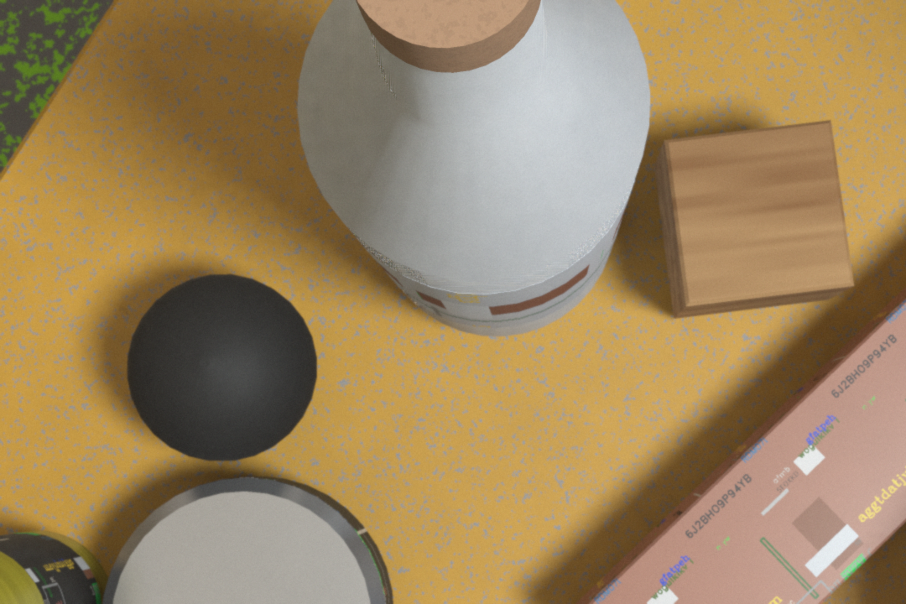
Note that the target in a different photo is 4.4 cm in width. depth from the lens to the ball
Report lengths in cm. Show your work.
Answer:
Physical size ≈ 5.5 cm
Opposite edges: (127, 367), (316, 367)
Apparent size = 316 - 127 = 189 px
Focal length ≈ 1750 px
Depth = focal length × physical size / apparent size = 1750 × 5.5 / 189 = 50.9 cm
